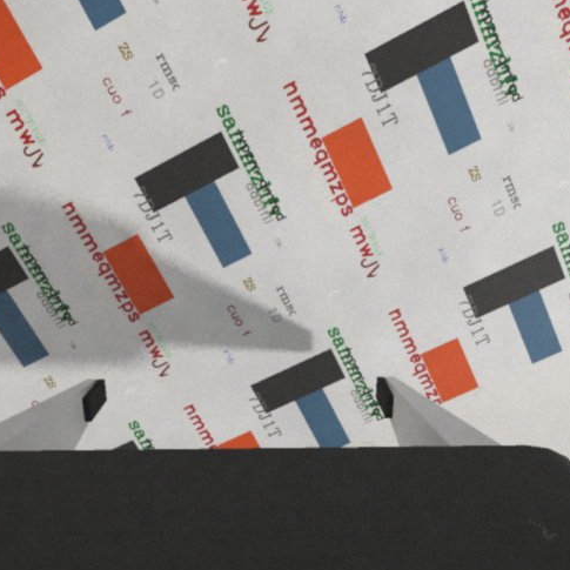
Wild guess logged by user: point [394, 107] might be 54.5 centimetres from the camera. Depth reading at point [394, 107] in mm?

Its depth is about 158 mm.

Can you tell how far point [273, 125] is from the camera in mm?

Close to 159 mm.

